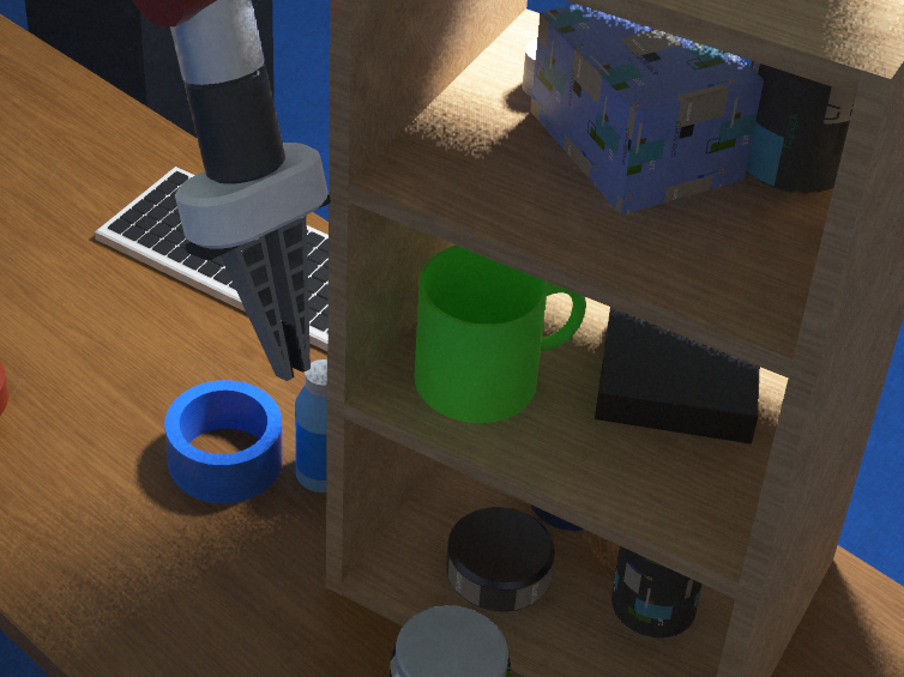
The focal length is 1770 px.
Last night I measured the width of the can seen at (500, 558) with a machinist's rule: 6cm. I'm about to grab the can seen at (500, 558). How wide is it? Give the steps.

Real size = 6.0 cm (your figure)
There's nothing to calculate: the width is 6.0 cm.
